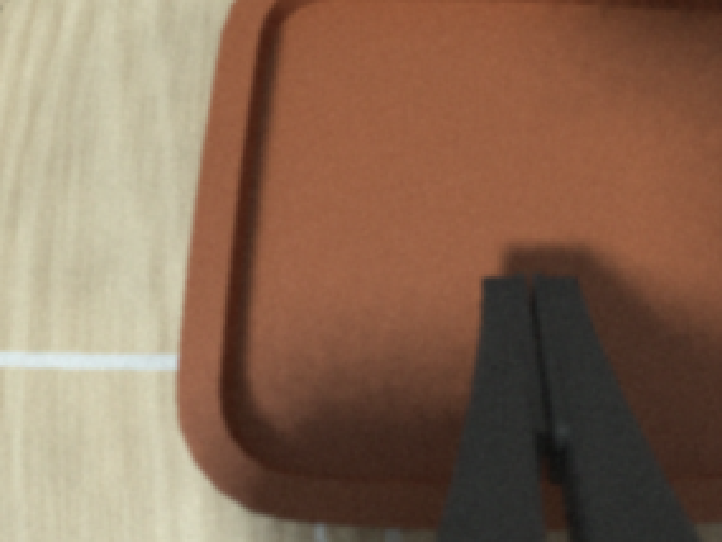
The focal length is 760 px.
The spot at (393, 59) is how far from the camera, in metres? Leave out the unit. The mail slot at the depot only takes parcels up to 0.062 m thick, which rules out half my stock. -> 0.127
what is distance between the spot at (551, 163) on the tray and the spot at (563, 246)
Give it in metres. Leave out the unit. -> 0.014
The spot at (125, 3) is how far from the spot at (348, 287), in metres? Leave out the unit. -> 0.073
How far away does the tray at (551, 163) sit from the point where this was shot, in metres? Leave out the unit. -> 0.12
